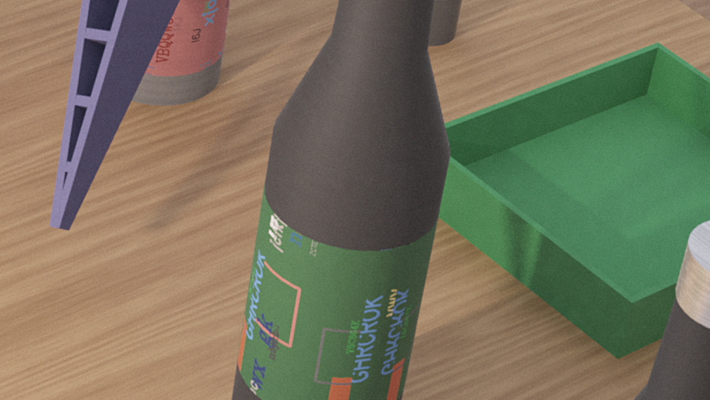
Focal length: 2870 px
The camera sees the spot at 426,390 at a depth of 107.7 cm.
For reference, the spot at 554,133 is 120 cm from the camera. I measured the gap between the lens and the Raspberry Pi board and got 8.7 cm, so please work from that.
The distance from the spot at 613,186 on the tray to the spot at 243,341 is 24.7 cm.
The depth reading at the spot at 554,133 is 120 cm.
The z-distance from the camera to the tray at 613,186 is 117.5 cm.
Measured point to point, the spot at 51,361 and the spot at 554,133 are 26.6 cm apart.
